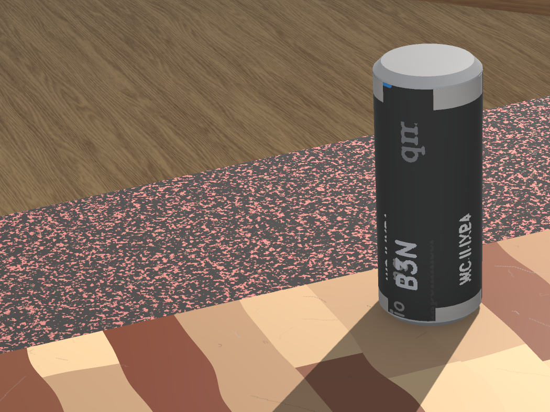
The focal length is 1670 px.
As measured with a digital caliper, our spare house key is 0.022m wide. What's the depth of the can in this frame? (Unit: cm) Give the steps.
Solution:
Real span ~ 5.2 cm
Edge pixels: (375, 184), (482, 184)
Apparent span = 482 - 375 = 107 px
Depth = focal length * real span / apparent span = 1670 * 5.2 / 107 = 81.2 cm
